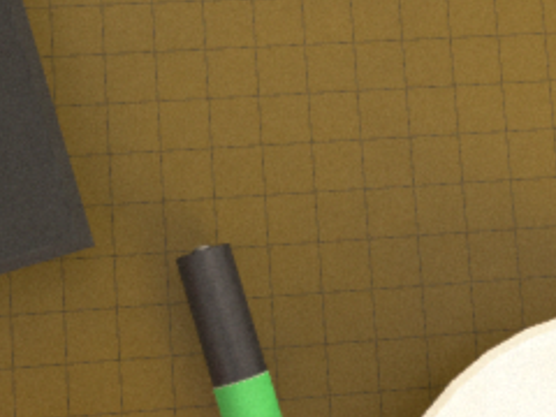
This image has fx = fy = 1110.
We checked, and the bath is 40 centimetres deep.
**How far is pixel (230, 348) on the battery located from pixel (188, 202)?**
Just about 5.3 centimetres.

